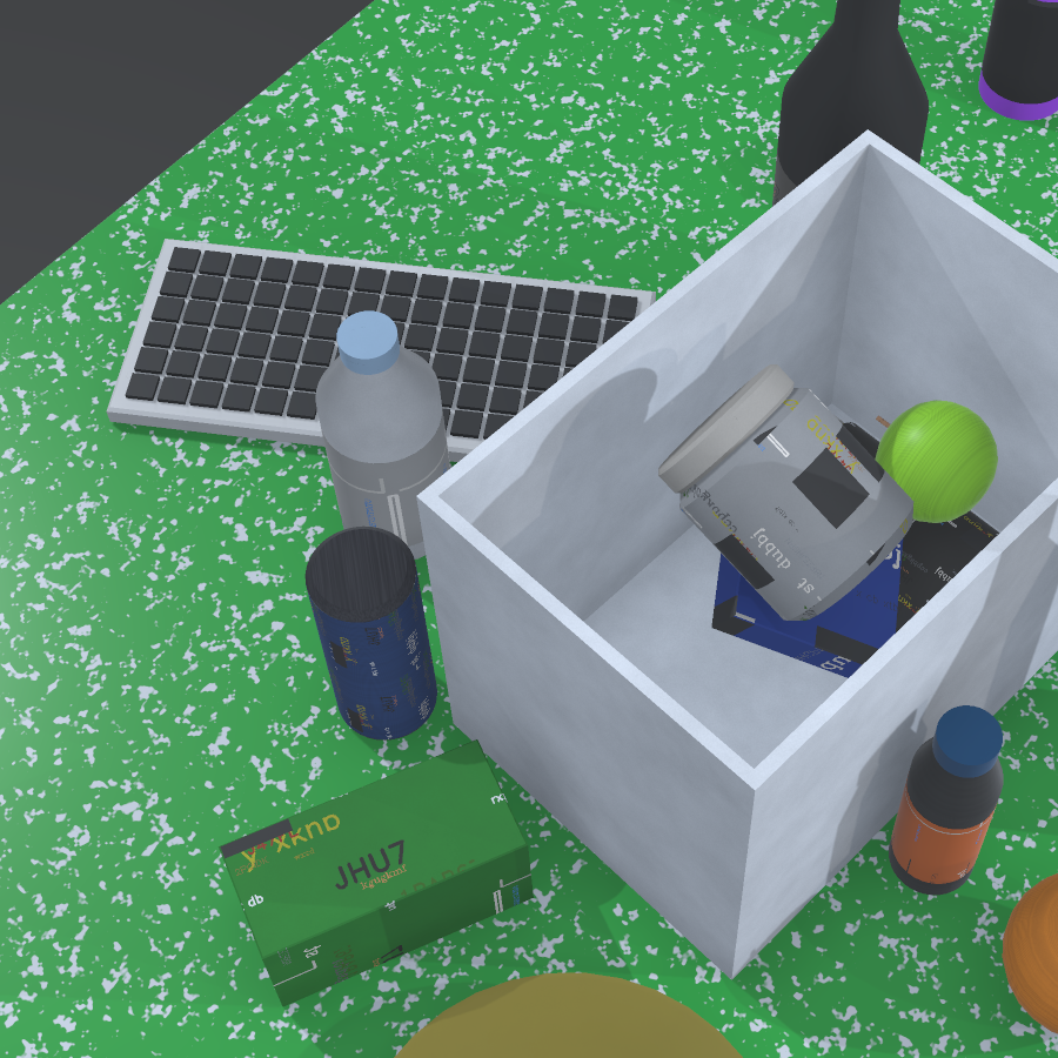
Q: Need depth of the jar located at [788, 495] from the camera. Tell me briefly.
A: About 901mm from the camera.
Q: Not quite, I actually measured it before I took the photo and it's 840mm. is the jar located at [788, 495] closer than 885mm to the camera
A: Yes.
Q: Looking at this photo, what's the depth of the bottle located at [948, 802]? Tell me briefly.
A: 871mm from the camera.
